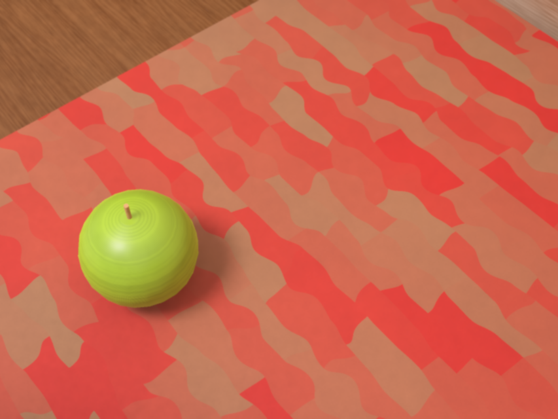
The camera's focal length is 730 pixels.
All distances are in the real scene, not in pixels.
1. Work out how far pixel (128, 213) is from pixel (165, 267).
about 3.3 centimetres
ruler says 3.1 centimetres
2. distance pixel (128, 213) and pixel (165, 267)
3.1 centimetres
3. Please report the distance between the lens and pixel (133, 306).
about 36 centimetres
